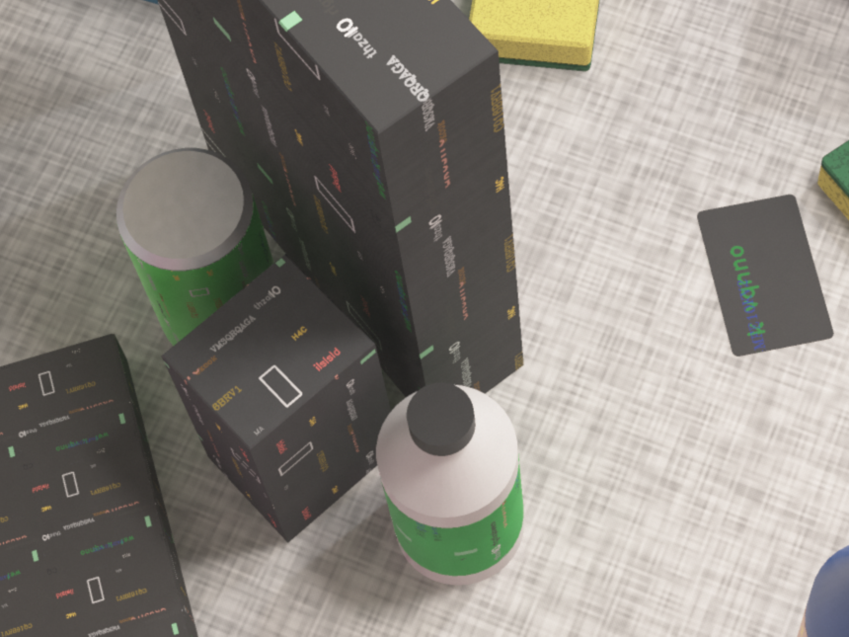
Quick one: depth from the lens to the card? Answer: 1139 mm.
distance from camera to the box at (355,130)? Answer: 854 mm.
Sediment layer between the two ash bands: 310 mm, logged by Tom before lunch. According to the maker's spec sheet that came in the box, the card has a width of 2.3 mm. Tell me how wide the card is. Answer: I think there's been a mix-up: it looks like 53 mm, not 2.3 mm.
